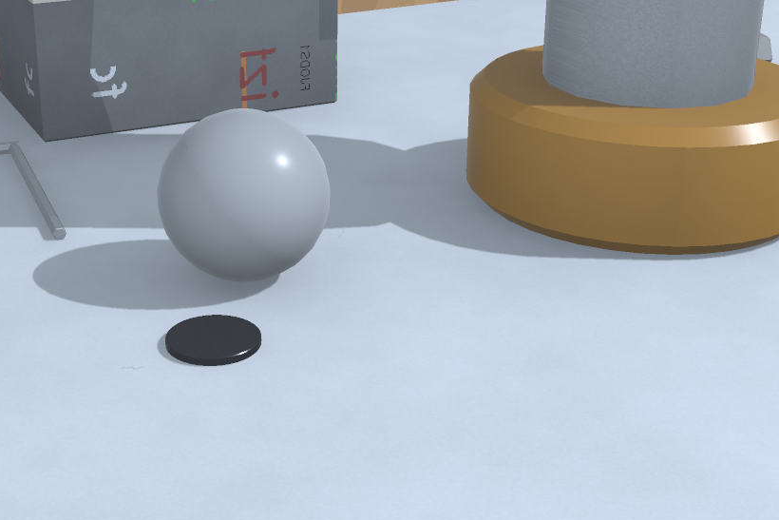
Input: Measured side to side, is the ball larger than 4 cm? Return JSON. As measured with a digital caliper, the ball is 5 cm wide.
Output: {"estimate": true}
